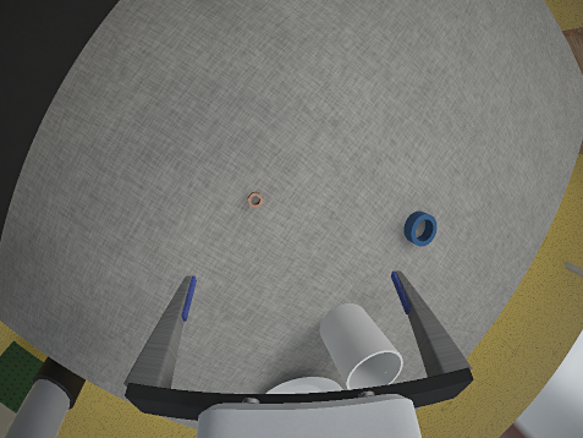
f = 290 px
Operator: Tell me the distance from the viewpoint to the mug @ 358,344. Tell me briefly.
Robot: Roughly 0.313m from the viewpoint.
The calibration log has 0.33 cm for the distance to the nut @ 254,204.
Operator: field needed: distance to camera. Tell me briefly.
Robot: It looks closer to 0.33m, so I'd double-check that 0.33 cm.
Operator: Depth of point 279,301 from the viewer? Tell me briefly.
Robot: Its depth is about 0.375m.
